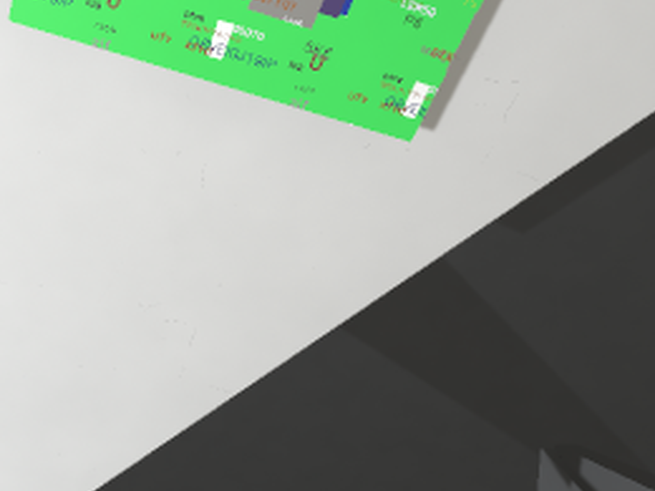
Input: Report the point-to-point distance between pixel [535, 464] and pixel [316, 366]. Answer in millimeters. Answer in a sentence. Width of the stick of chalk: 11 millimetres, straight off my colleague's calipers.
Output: The direct distance between pixel [535, 464] and pixel [316, 366] works out to 479 millimetres.
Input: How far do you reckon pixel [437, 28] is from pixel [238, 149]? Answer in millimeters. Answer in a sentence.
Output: The distance from pixel [437, 28] to pixel [238, 149] is 84 millimetres.
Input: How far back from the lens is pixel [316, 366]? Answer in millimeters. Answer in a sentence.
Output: Relative to the camera, pixel [316, 366] sits at a depth of 1362 millimetres.
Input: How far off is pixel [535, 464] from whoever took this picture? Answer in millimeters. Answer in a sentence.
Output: The distance from the camera to pixel [535, 464] is 1559 millimetres.
